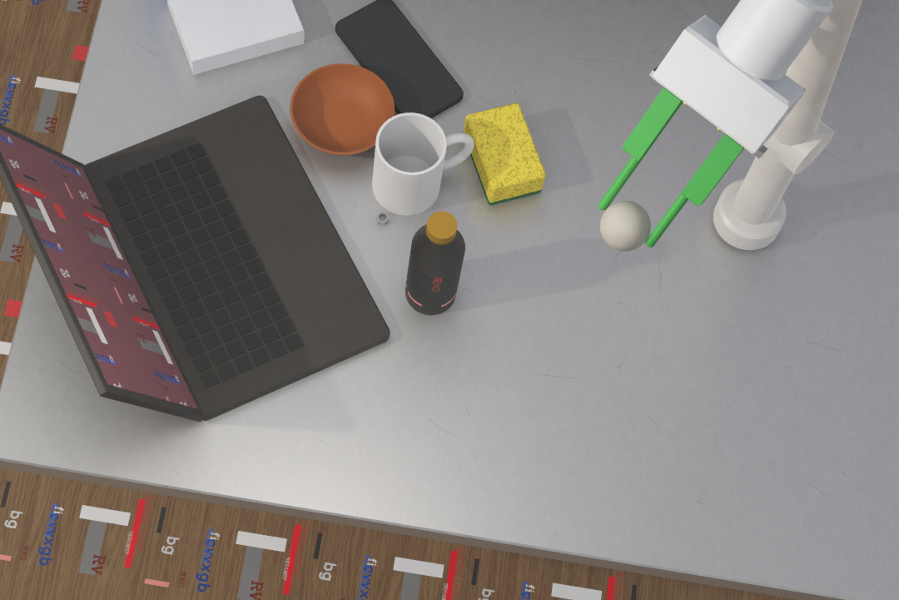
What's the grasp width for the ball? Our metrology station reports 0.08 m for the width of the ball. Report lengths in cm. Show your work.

Real size ≈ 8.0 cm, as given
So the width is 8.0 cm.
